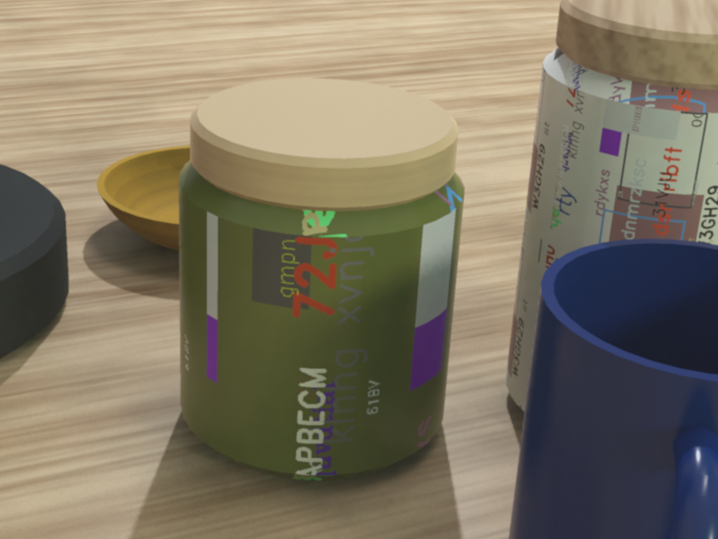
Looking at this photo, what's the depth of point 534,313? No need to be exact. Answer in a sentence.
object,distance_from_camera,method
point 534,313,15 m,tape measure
That 15 m doesn't fit this picture. I'd estimate 15 inches.
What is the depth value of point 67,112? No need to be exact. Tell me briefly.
Close to 26 inches.
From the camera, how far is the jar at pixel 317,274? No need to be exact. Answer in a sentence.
It's roughly 13 inches from the lens.
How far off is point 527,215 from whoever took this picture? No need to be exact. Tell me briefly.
Depth: 15 inches.
